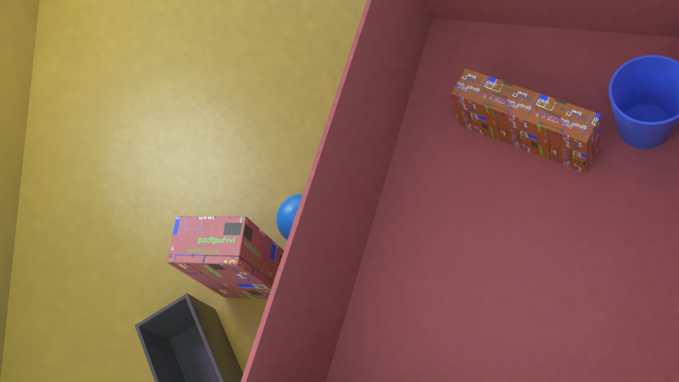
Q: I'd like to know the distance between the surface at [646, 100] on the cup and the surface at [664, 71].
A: Roughly 5.9 cm.
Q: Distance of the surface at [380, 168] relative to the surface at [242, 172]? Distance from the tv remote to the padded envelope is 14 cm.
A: Roughly 21.6 cm.
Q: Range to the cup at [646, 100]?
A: Roughly 89.9 cm.
